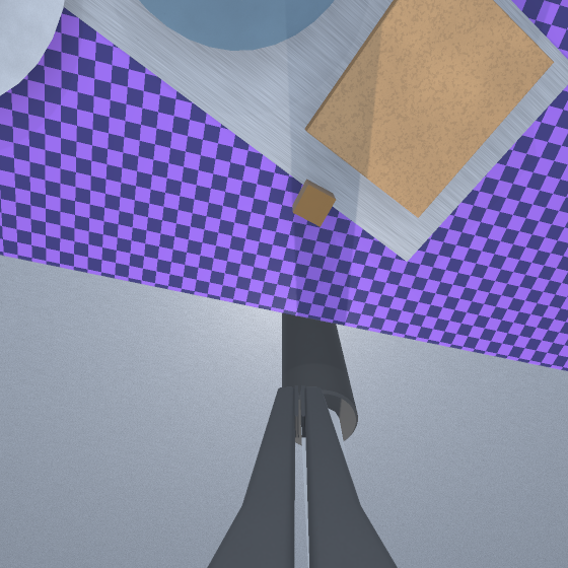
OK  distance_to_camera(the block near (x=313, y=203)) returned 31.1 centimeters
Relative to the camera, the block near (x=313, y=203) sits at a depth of 31.1 centimeters.
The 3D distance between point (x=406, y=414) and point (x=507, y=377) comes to 35.4 centimeters.
